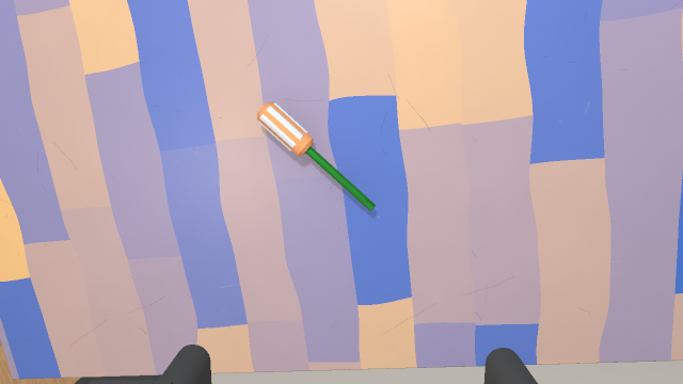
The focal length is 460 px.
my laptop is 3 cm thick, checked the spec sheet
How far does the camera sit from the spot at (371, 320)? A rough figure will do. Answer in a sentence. That's 45 cm.
